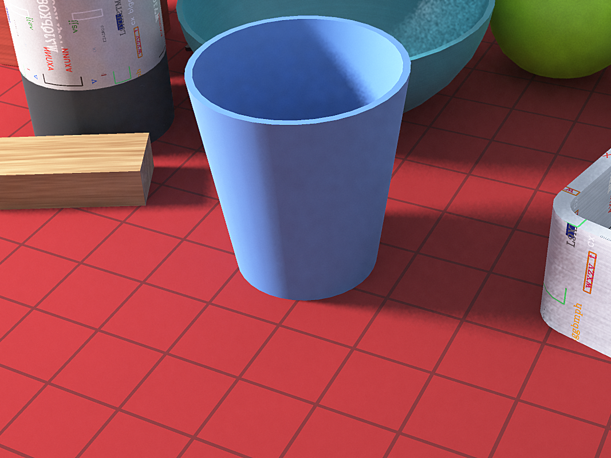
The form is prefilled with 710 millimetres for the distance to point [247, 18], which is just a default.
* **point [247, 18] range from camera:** 610 millimetres
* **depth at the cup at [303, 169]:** 398 millimetres
